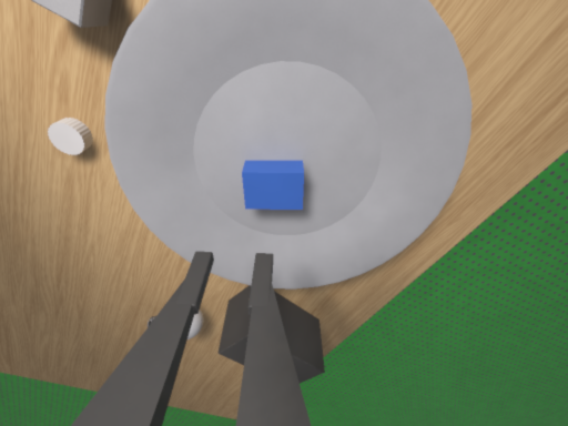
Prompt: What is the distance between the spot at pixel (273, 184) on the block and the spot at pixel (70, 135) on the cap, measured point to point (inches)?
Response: The distance is about 5.6in.

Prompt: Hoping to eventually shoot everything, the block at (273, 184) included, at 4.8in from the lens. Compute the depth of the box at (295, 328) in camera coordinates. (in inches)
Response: Roughly 11.4in.

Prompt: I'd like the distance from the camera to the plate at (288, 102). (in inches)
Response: Looks like 7.3in.

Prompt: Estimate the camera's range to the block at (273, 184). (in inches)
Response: 7.9in, roughly.

